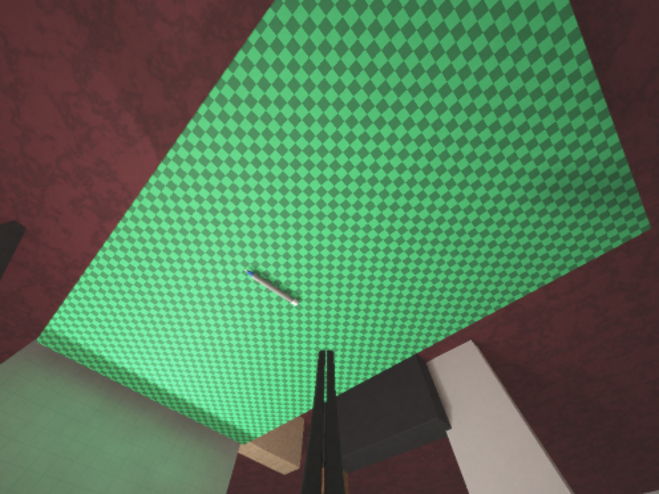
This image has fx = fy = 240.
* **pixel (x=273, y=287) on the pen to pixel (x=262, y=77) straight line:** 11.4 inches
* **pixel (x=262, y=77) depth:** 10.9 inches
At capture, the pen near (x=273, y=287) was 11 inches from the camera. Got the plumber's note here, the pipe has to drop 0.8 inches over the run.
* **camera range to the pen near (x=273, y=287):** 11 inches
